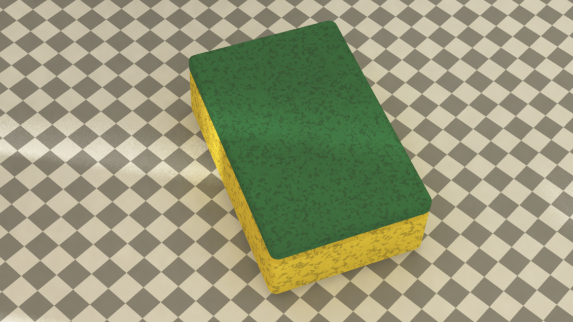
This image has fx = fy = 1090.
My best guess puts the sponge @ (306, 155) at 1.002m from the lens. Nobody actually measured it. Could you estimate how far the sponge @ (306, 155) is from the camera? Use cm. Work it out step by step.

Actual size ≈ 6.1 cm
Opposite edges: (224, 186), (386, 117)
Size in the image = sqrt((386 - 224)^2 + (186 - 117)^2) = 176 px
Distance from the camera = focal length * actual size / size in the image = 1090 * 6.1 / 176 = 37.8 cm
